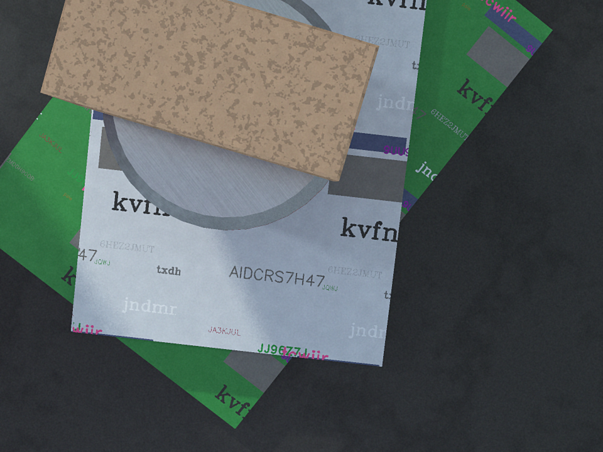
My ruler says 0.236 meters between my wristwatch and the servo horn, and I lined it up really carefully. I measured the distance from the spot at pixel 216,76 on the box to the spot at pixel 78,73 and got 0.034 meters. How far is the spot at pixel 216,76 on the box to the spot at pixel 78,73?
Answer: 0.034 meters.
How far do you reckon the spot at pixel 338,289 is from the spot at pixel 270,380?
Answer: 0.057 meters.
